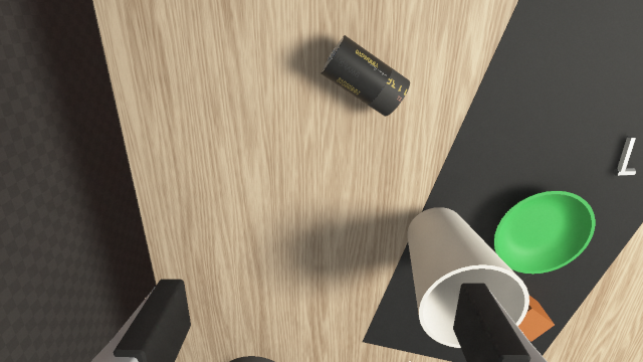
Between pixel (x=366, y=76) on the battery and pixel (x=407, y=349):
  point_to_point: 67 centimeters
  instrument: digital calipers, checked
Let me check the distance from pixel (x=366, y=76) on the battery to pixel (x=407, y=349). I get 67 centimeters.
